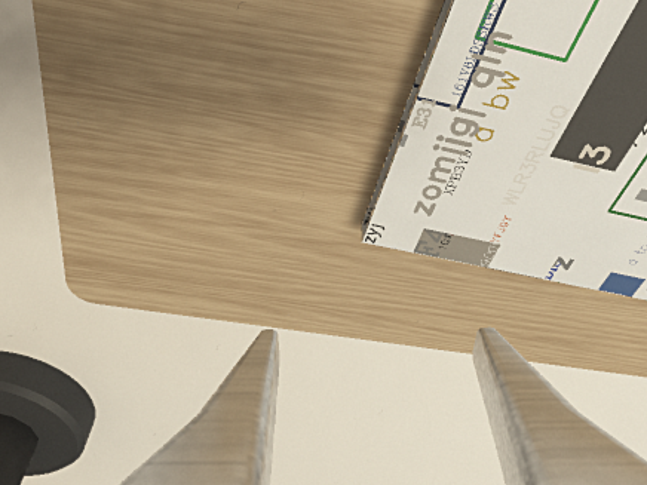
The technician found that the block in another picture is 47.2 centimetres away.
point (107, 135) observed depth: 21.7 centimetres
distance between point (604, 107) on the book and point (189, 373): 23.4 centimetres
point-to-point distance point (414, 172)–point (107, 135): 11.8 centimetres
